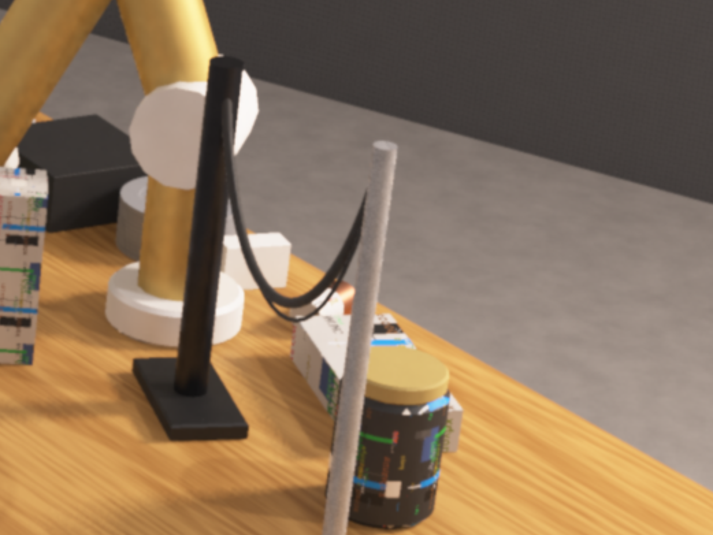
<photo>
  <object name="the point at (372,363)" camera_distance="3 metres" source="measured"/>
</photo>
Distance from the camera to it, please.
3 metres.
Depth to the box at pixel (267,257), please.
3.48 metres.
